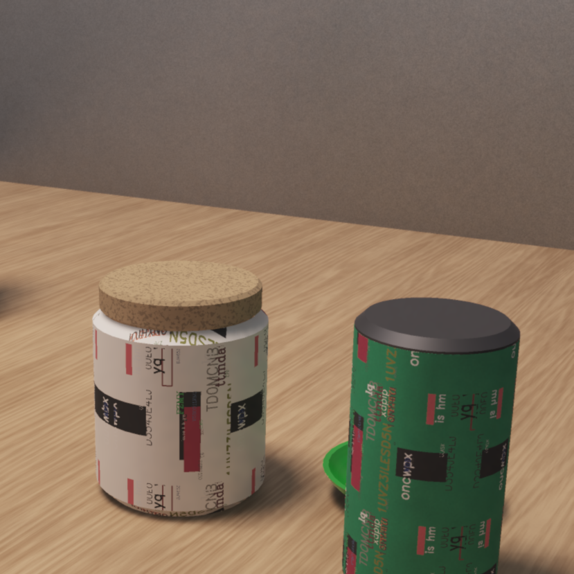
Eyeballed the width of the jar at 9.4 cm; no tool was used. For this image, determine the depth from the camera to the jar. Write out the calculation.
Actual span ≈ 8.6 cm
Edges: (94, 388), (266, 388)
Span in the image = 266 − 94 = 172 px
Focal length ≈ 1070 px
Depth = focal length × actual span ÷ span in the image = 1070 × 8.6 ÷ 172 = 53.5 cm
